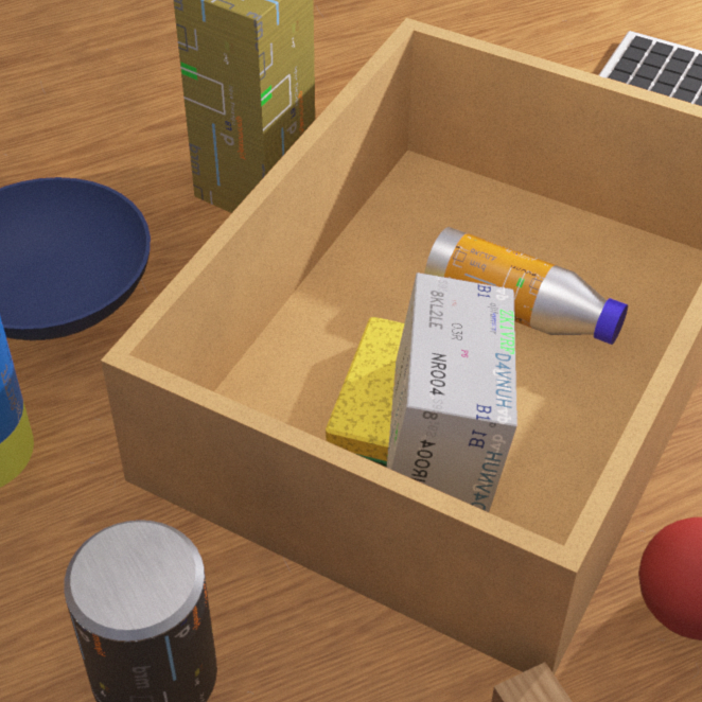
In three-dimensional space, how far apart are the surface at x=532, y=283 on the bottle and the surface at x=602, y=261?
about 0.103 metres
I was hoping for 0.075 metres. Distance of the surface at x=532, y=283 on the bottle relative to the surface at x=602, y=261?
about 0.103 metres
